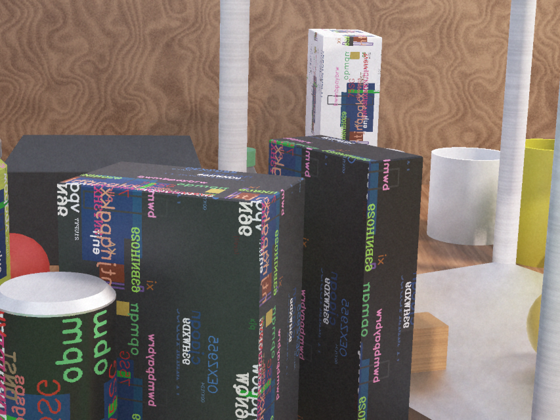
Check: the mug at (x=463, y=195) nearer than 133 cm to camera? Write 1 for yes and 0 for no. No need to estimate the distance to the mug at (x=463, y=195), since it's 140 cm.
0
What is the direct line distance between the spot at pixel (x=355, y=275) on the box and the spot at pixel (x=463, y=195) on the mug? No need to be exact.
It comes to 70 cm.
